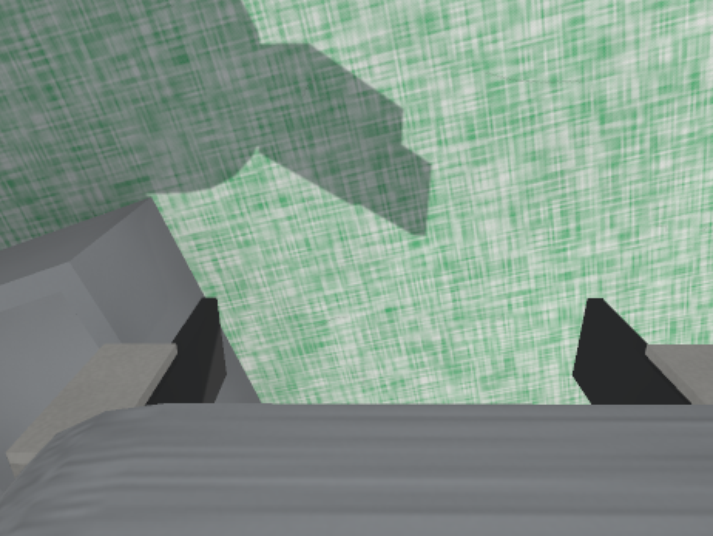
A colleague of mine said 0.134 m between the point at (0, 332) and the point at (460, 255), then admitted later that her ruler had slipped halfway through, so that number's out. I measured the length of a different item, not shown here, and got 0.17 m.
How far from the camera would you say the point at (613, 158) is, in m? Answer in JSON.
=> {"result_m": 0.145}
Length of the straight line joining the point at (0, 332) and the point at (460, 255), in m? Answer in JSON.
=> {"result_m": 0.153}
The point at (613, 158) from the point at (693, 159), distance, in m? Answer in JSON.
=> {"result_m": 0.024}
